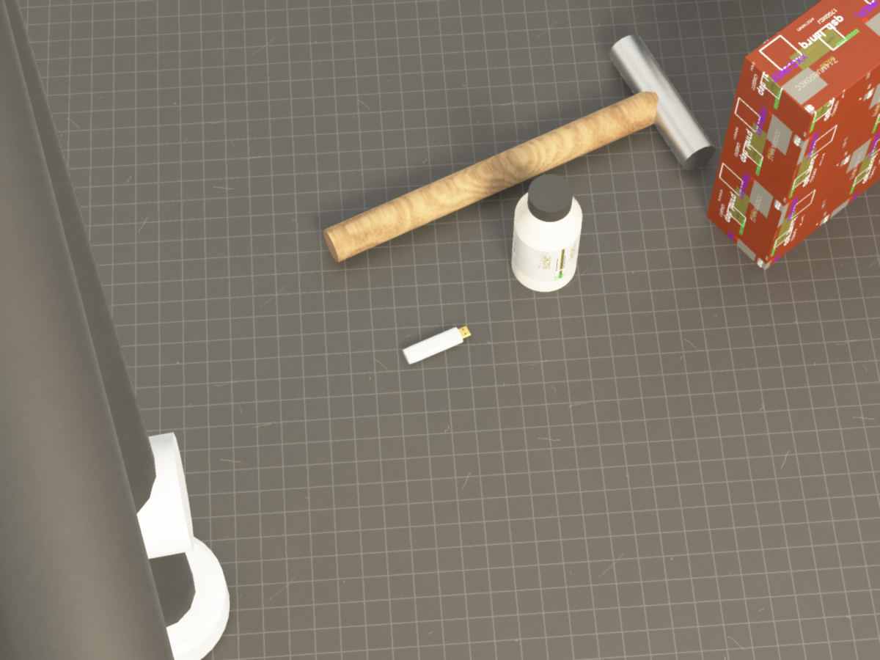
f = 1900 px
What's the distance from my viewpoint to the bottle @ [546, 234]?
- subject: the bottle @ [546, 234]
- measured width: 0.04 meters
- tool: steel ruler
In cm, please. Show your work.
Real span = 4.0 cm (given)
Edge pixels: (513, 229), (579, 235)
Span in the image = √((579 − 513)² + (235 − 229)²) = 66 px
Distance from the camera = focal length × real span / span in the image = 1900 × 4.0 / 66 = 115.2 cm
